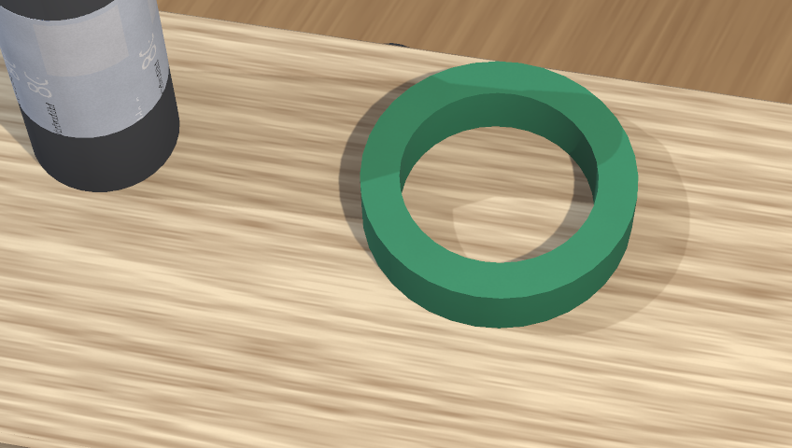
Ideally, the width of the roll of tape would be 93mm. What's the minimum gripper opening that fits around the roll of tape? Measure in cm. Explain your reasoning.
Distance from the camera: about 76.3 cm
Endpoints: (360, 195), (637, 195)
Size in pixels = 637 - 360 = 277 px
Focal length: about 2010 px
Actual size = distance from the camera * size in pixels / focal length = 76.3 * 277 / 2010 = 10.5 cm
